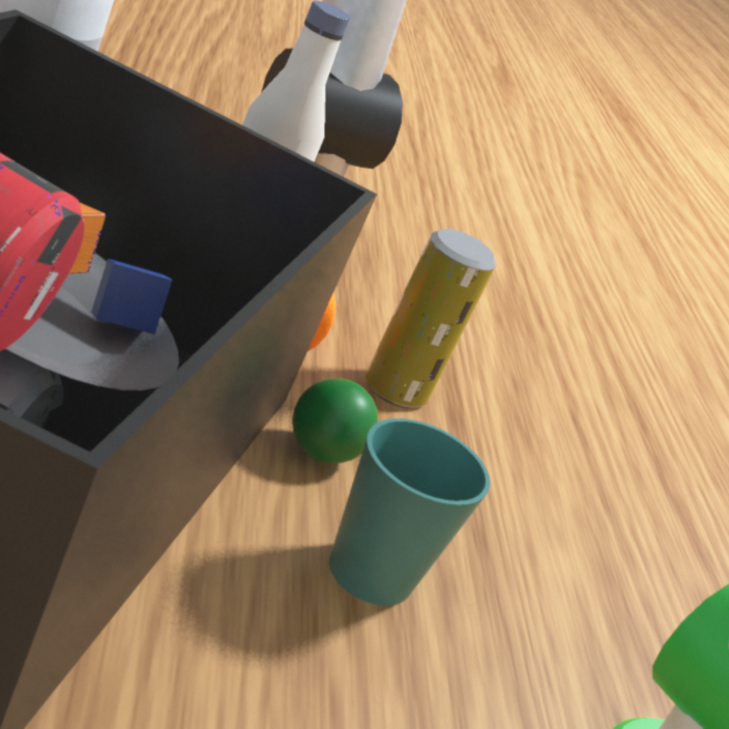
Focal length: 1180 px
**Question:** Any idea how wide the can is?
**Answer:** 5.1 cm

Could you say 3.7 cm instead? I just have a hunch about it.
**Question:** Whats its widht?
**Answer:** 5.1 cm

